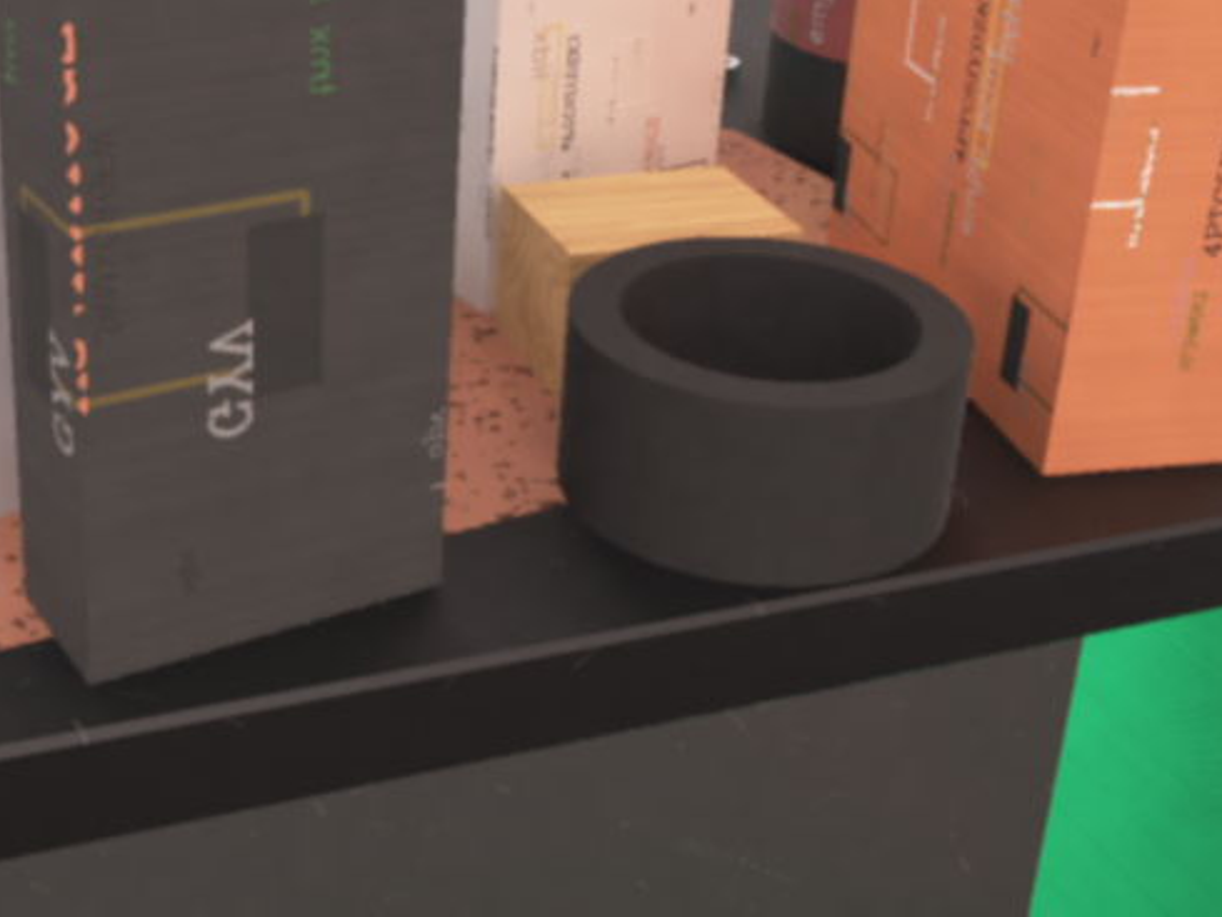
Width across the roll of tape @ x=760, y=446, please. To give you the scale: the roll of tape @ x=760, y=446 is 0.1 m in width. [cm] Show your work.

True size: about 10.0 cm, as given
There's nothing to calculate: the width is 10.0 cm.
